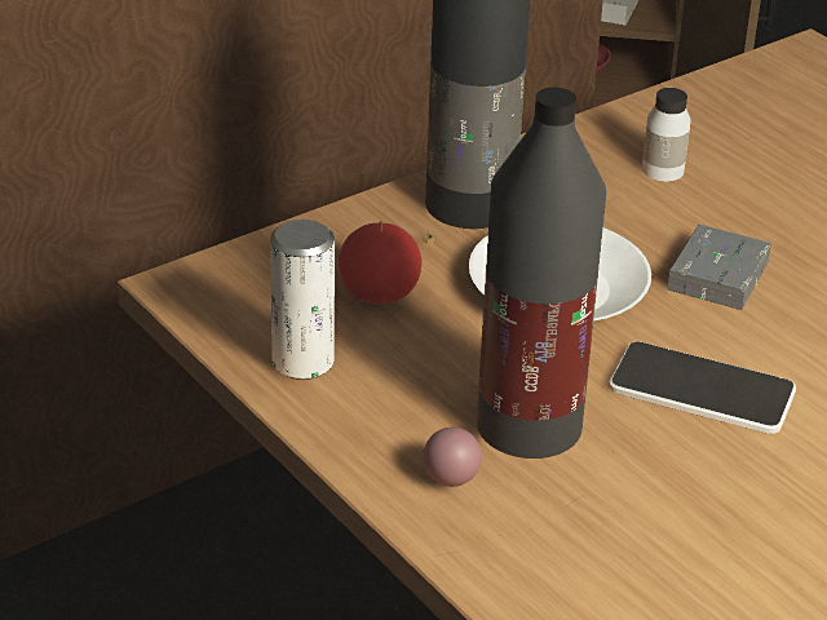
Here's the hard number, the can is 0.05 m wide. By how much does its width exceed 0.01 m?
It works out to 0.04 m.
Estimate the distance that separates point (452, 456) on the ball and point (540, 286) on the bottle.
I get 0.15 m.
